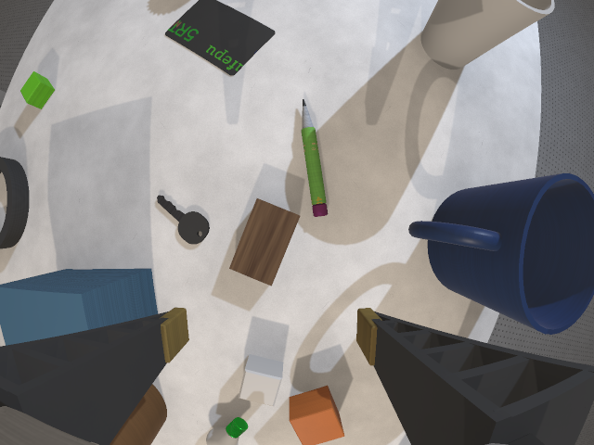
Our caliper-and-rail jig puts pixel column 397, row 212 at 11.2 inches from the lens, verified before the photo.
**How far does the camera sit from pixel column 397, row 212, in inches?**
From what you told me, 11.2 inches.

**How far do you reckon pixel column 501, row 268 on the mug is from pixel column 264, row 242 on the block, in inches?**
I get 7.6 inches.

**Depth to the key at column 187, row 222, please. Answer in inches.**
The depth is 10.9 inches.

